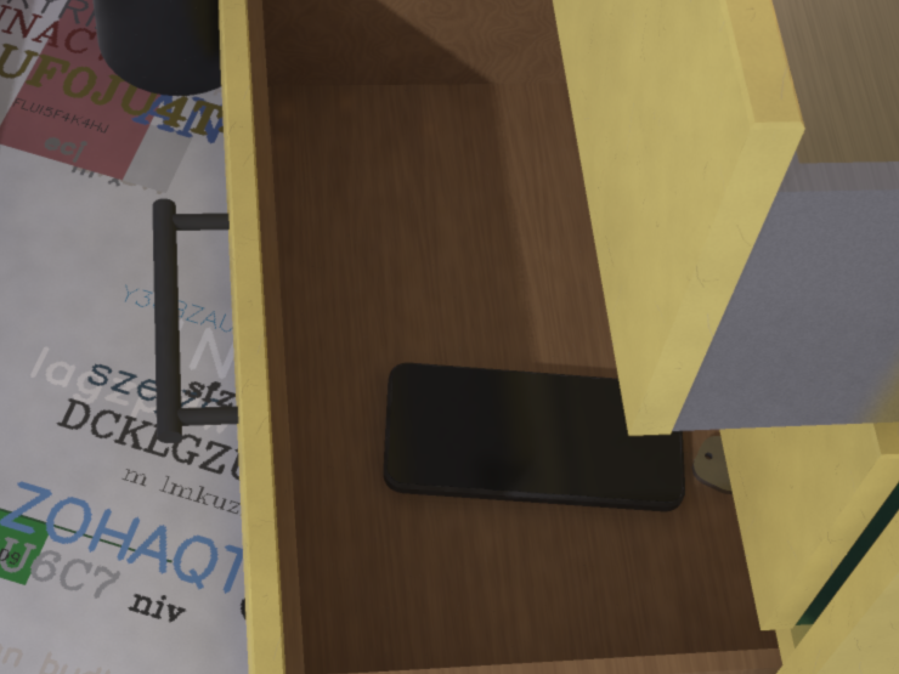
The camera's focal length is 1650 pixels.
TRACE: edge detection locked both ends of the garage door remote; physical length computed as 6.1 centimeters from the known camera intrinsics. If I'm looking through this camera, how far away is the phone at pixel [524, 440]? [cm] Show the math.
Actual size ≈ 14.6 cm
Endpoints: (386, 426), (683, 447)
Size in the image = √((683 - 386)² + (447 - 426)²) = 298 px
Distance = focal length · actual size / size in the image = 1650 · 14.6 / 298 = 80.8 cm
